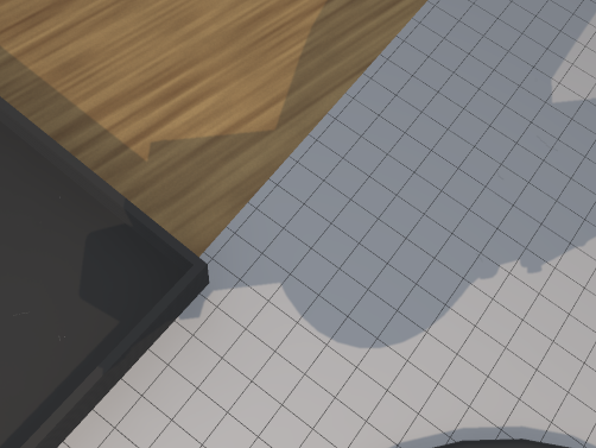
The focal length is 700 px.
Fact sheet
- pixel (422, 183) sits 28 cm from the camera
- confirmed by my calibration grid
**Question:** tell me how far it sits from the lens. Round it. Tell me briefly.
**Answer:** In camera coordinates, pixel (422, 183) has a depth of 28 cm.

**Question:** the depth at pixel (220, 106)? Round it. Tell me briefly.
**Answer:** The distance between the lens and pixel (220, 106) is 29 cm.

